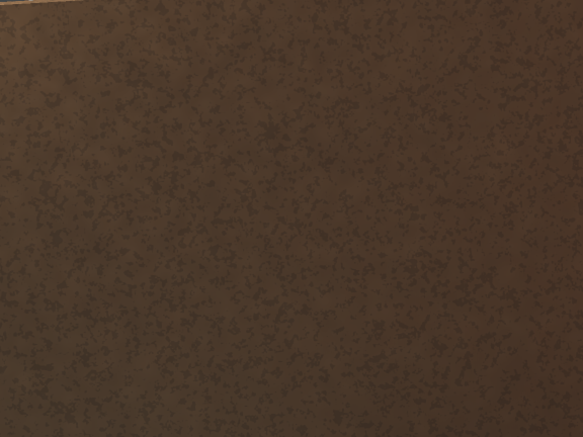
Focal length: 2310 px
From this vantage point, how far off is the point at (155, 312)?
501 millimeters
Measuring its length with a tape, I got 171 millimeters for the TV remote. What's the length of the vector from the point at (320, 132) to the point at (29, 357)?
80 millimeters
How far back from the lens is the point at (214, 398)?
505 millimeters
